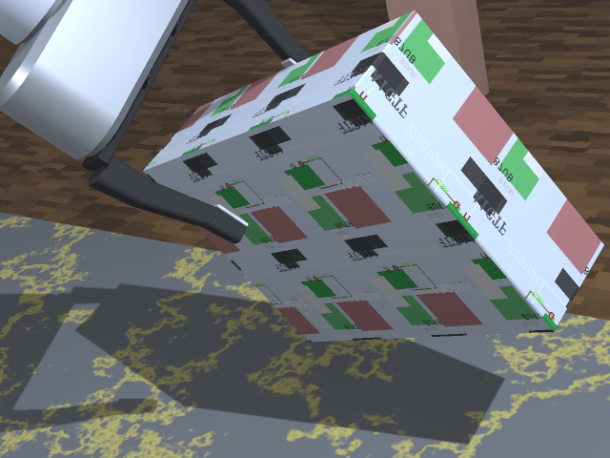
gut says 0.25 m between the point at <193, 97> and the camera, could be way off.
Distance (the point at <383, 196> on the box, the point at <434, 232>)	0.031 m.
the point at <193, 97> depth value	3.381 m.
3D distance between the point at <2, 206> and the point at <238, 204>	2.421 m.
